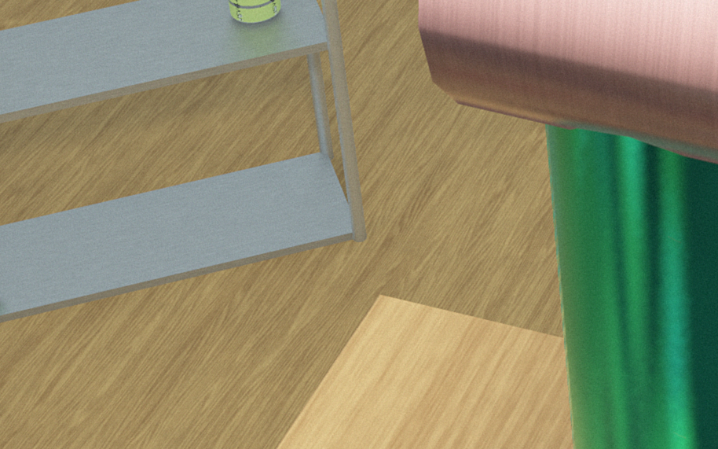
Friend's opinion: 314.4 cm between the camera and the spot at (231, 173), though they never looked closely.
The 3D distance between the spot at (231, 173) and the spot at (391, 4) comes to 49.7 cm.
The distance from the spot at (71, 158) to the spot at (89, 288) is 32.5 cm.
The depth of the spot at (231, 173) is 261.2 cm.
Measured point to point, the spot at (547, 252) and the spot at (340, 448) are 128.7 cm apart.
